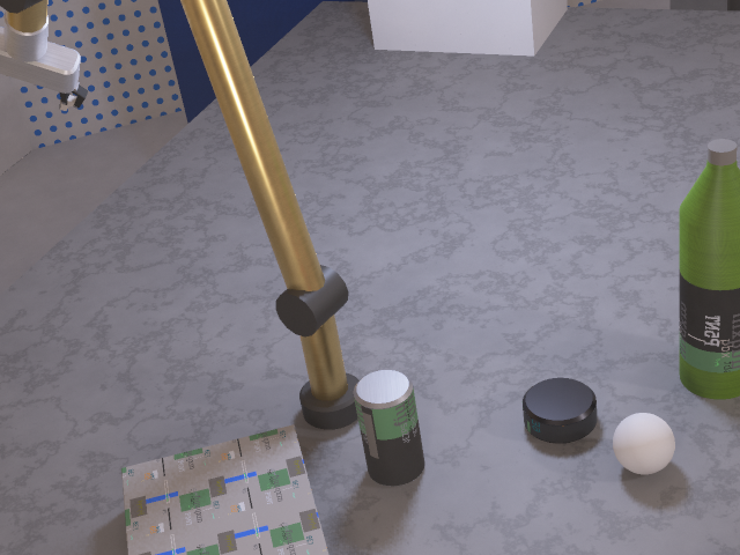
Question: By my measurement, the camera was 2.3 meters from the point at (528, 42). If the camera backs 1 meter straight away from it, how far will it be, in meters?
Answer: 3.3 meters

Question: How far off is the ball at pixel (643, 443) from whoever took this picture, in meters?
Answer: 1.31 meters

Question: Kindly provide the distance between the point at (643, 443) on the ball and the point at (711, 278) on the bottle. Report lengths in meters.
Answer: 0.2 meters

